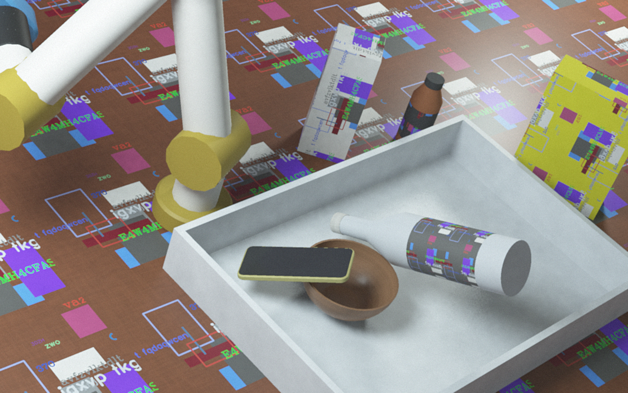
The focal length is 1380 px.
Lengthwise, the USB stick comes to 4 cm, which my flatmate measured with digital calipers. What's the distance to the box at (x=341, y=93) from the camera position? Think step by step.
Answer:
True size ≈ 21.3 cm
Opposite edges: (320, 157), (363, 31)
Size in pixels = √((363 − 320)² + (157 − 31)²) = 133 px
Depth = focal length × true size / size in pixels = 1380 × 21.3 / 133 = 221.0 cm
